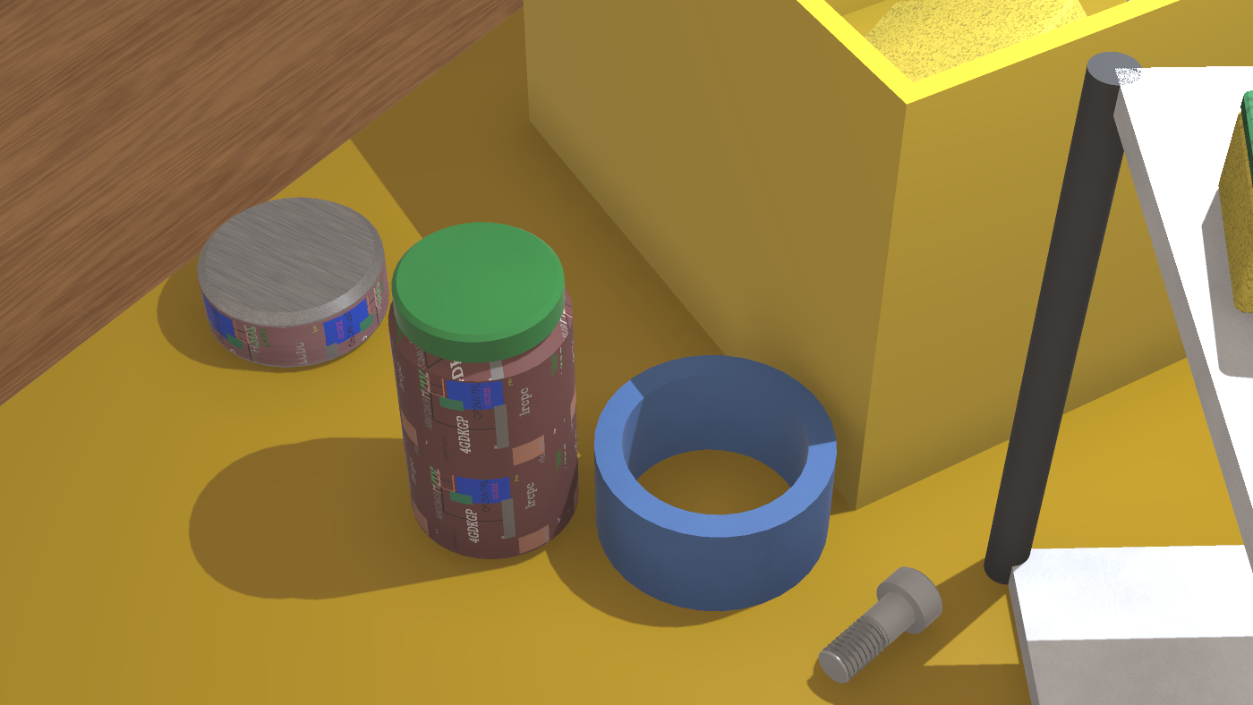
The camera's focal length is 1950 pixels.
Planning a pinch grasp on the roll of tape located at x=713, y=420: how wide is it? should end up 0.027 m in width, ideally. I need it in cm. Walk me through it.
Distance ≈ 78.0 cm
Opposite edges: (595, 483), (832, 483)
Size in pixels = 832 - 595 = 237 px
Actual size = distance * size in pixels / focal length = 78.0 * 237 / 1950 = 9.5 cm
